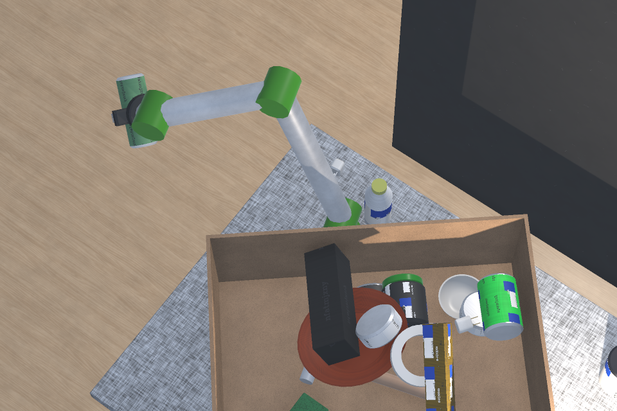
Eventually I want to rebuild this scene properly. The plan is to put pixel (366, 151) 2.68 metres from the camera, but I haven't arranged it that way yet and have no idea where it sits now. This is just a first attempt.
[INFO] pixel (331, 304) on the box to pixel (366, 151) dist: 1.14 metres
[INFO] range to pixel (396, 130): 3.65 metres
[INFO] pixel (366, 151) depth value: 3.74 metres
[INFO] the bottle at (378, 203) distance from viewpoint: 2.81 metres
